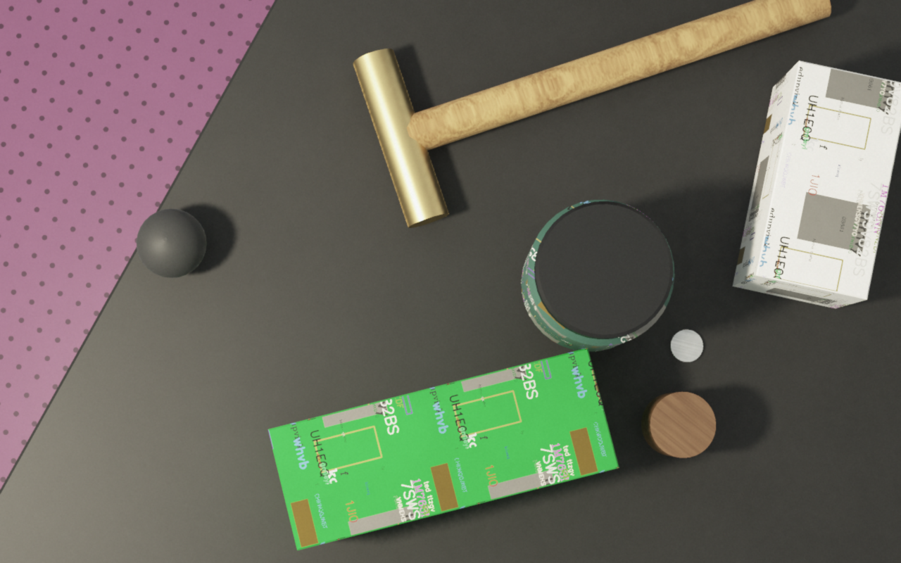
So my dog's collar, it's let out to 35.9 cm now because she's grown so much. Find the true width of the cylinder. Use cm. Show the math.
Depth ≈ 94.2 cm
Edge pixels: (641, 425), (715, 425)
Span in pixels = 715 − 641 = 74 px
Focal length ≈ 1560 px
Real span = depth × span in pixels / focal length = 94.2 × 74 / 1560 = 4.5 cm
